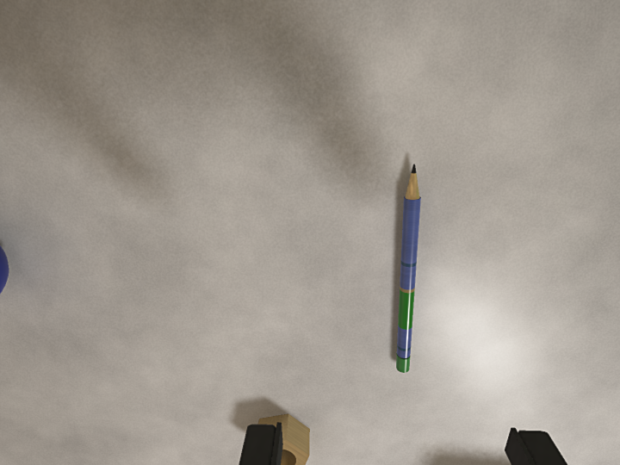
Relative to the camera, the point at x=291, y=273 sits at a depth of 0.17 metres.
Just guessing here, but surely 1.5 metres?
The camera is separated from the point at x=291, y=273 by 0.17 metres.
